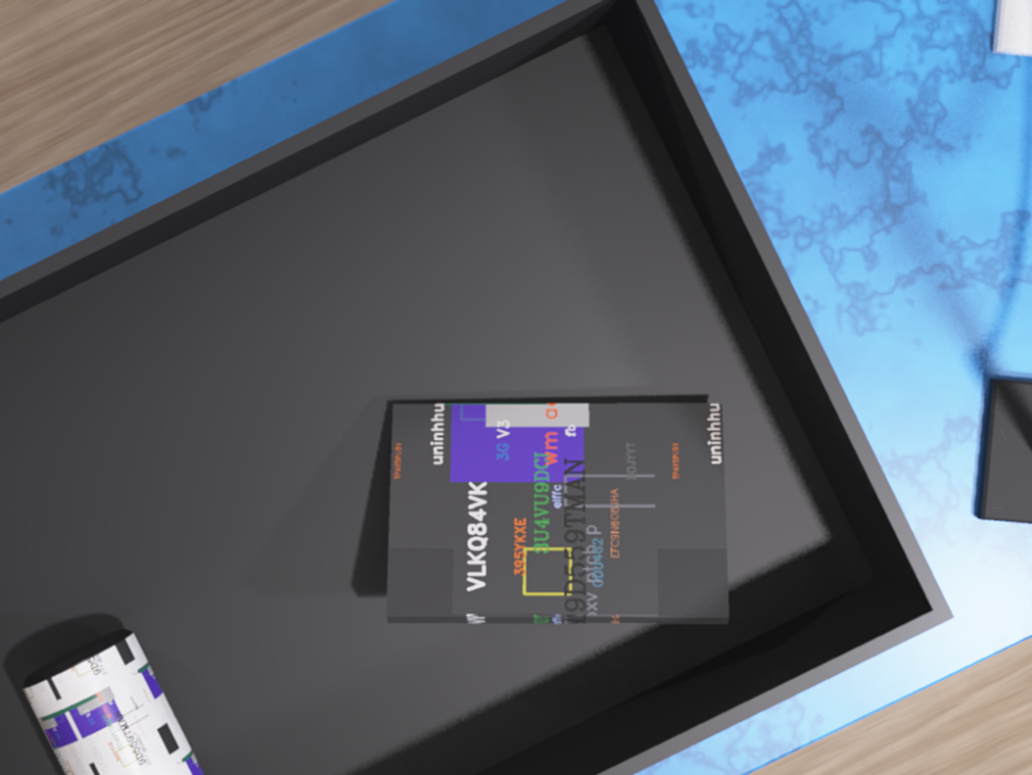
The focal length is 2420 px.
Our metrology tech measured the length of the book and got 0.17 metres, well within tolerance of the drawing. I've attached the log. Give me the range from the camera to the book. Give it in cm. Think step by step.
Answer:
True span = 17.0 cm (your figure)
Edge pixels: (390, 513), (725, 513)
Apparent span = 725 - 390 = 335 px
Distance from the camera = focal length · true span / apparent span = 2420 · 17.0 / 335 = 122.8 cm
